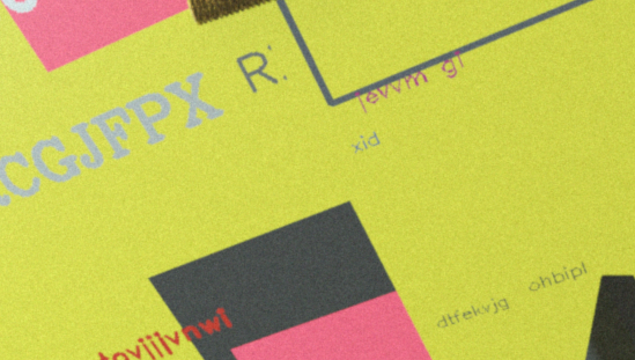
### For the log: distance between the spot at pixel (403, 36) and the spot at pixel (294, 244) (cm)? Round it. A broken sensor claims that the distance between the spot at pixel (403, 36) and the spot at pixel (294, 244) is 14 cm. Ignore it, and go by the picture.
About 10 cm.

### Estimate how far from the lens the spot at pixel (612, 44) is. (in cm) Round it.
About 32 cm.

